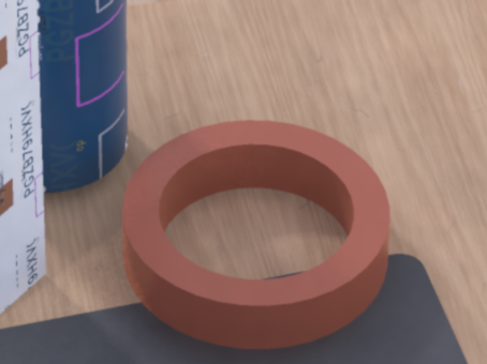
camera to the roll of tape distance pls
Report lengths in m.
About 1.53 m.
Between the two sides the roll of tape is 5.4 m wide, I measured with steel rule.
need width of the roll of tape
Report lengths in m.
I think there's been a mix-up: it looks like 0.1 m, not 5.4 m.
